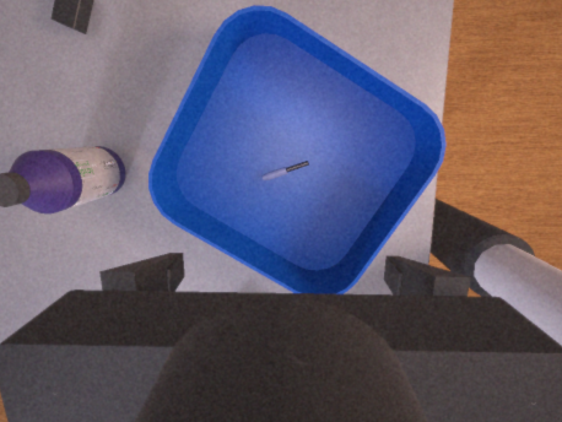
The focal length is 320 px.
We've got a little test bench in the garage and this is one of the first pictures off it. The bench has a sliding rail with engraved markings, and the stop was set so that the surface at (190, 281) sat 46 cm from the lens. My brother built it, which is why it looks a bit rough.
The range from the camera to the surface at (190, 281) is 46 cm.
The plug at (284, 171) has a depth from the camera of 40 cm.
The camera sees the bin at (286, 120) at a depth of 40 cm.
